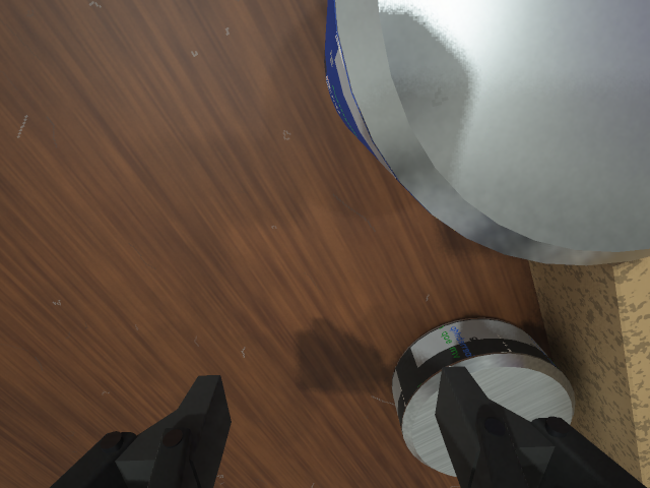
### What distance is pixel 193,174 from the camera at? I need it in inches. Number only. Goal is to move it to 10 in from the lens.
5.9

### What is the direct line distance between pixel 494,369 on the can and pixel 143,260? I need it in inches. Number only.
6.8

